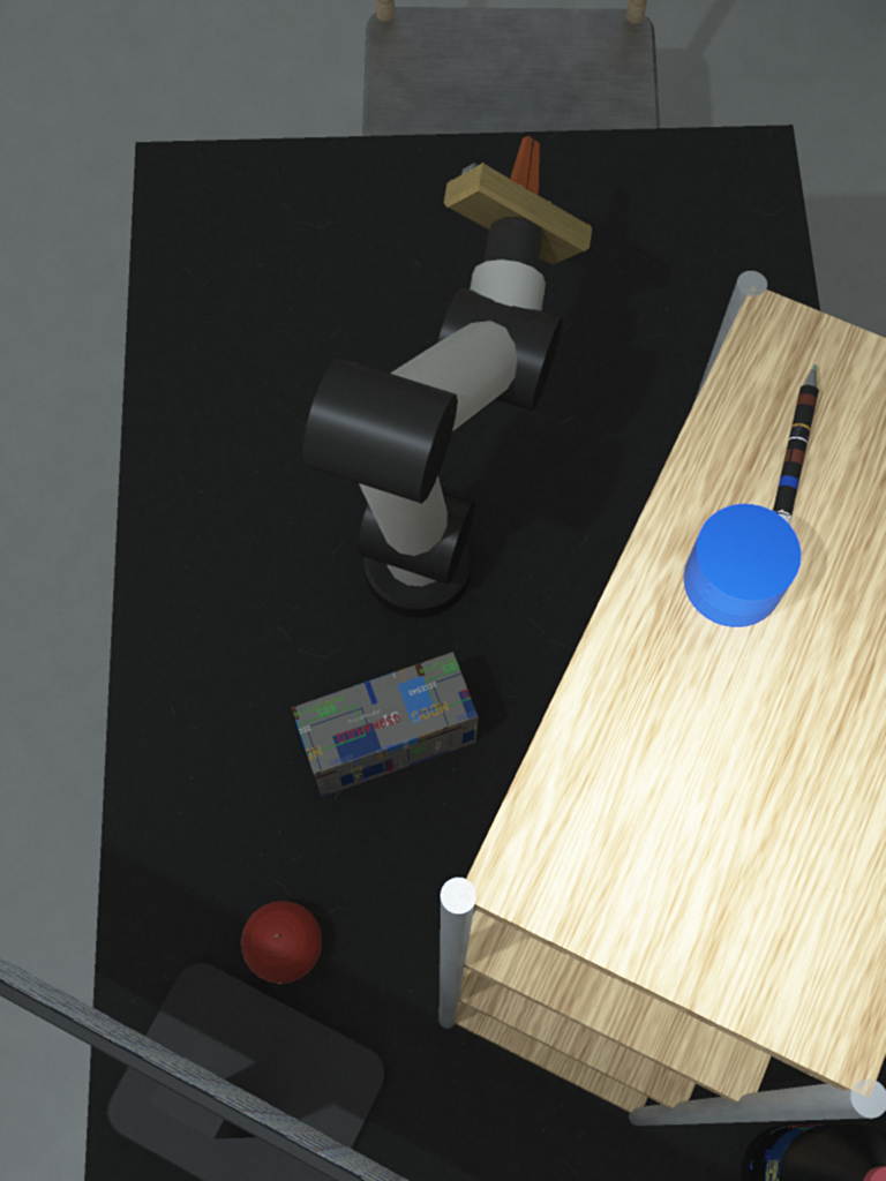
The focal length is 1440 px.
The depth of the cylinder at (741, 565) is 25.9 in.
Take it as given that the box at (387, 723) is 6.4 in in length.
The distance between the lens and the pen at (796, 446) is 28.2 in.
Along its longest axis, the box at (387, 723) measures 6.4 in.
